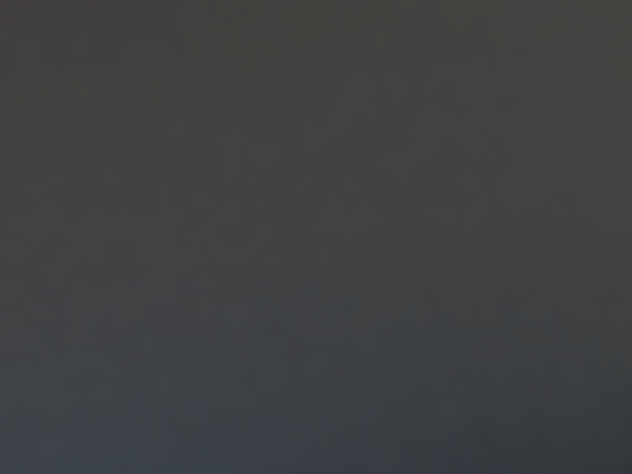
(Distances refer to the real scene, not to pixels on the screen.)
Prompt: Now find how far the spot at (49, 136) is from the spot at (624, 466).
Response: 26.7 cm

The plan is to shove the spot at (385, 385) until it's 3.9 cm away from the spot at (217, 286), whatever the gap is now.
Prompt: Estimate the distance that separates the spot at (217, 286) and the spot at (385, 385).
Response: 7.8 cm

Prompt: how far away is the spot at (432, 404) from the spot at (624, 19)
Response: 14.5 cm

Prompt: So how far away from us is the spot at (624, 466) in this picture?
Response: 70.4 cm

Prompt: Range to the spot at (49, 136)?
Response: 52.8 cm

